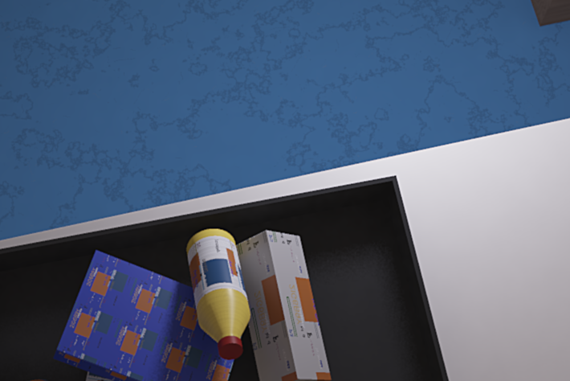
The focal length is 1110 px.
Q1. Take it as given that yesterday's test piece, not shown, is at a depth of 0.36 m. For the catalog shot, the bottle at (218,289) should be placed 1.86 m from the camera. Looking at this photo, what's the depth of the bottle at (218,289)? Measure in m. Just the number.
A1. 1.4

